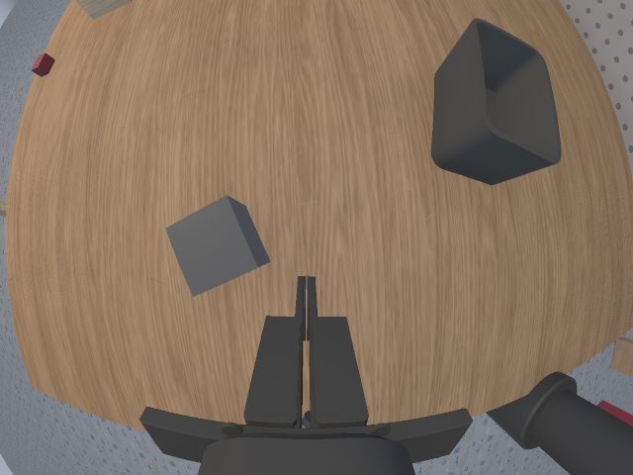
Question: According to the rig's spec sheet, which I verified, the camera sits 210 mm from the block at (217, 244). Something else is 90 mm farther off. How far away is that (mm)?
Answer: 300 mm.

